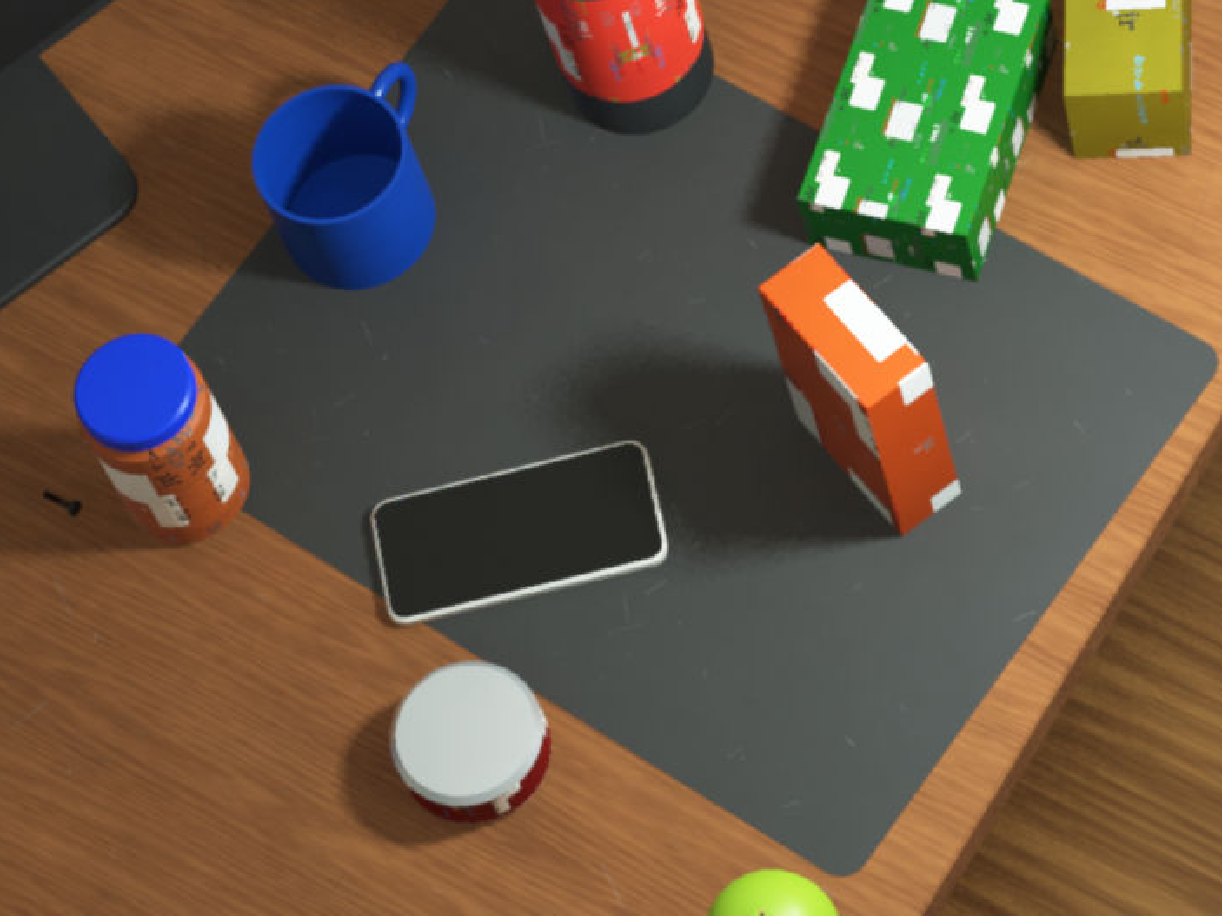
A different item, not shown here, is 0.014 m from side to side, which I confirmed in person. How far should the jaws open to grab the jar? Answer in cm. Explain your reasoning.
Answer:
Depth ≈ 285.5 cm
Edge pixels: (104, 471), (217, 405)
Size in the image = √((217 − 104)² + (471 − 405)²) = 131 px
Focal length ≈ 5170 px
Physical size = depth × size in the image / focal length = 285.5 × 131 / 5170 = 7.2 cm
